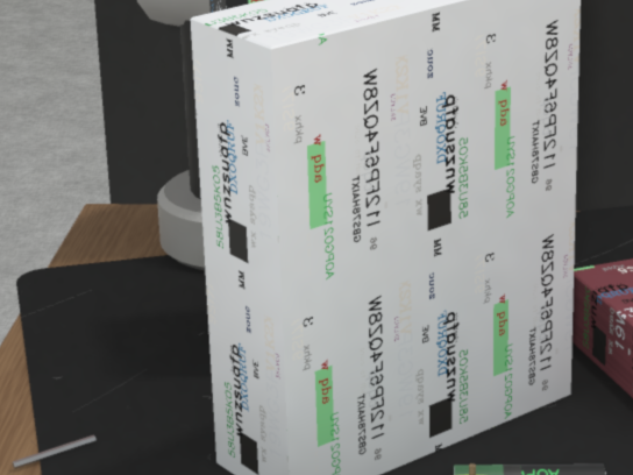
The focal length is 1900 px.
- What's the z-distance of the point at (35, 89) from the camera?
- 134.6 inches
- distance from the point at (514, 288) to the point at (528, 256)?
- 0.6 inches
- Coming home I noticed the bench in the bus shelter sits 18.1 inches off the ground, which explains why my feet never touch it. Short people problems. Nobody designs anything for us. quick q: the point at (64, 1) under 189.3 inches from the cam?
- yep
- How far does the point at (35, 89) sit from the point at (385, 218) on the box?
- 105.4 inches
